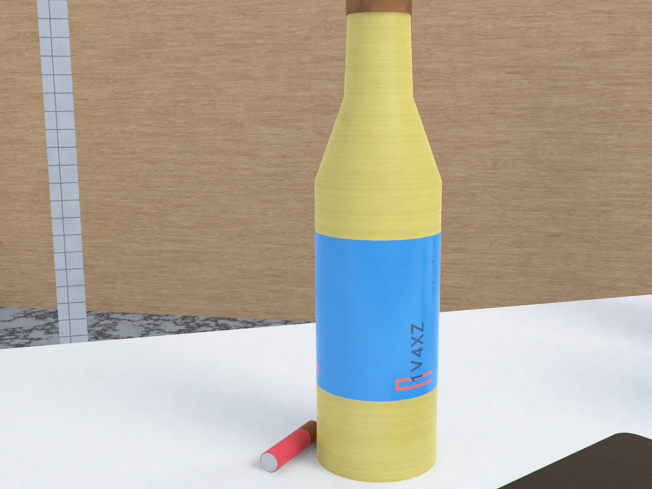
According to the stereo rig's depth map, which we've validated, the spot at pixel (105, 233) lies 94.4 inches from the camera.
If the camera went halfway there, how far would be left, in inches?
47.2 inches.
